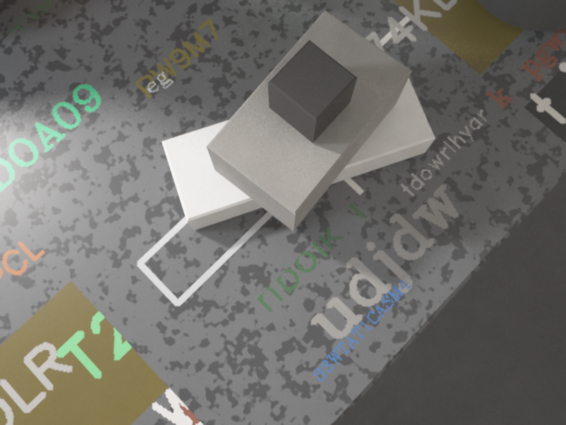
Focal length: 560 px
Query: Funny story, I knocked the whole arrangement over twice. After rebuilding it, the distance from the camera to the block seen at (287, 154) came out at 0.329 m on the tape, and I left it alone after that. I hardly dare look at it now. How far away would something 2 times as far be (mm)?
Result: 658 millimetres
